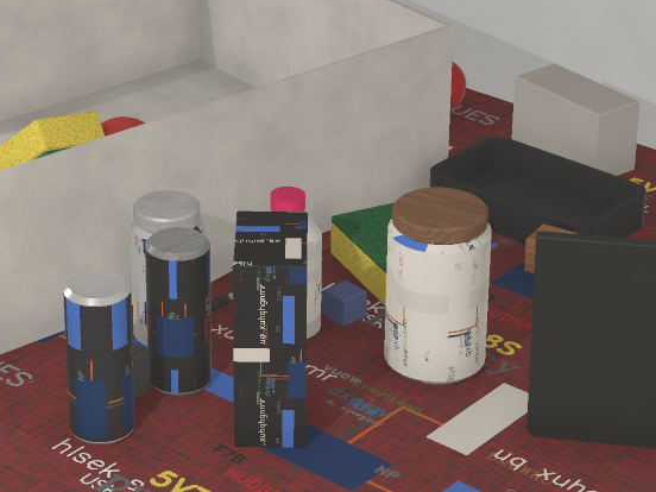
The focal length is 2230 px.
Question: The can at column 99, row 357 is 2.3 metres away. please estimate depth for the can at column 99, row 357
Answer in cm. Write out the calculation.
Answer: Depth ≈ 230.0 cm (given)
Answer: 230.0 cm
